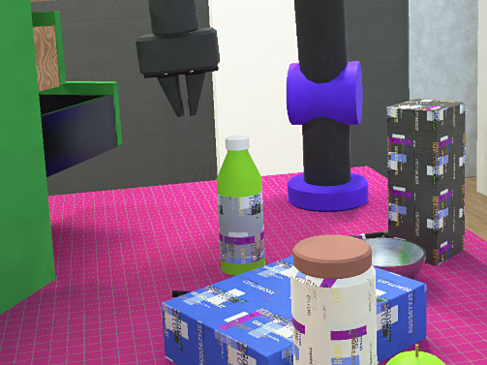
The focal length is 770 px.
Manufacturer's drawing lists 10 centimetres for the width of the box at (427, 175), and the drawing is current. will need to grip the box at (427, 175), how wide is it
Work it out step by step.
True size = 10.0 cm (given)
There's nothing to calculate: the width is 10.0 cm.
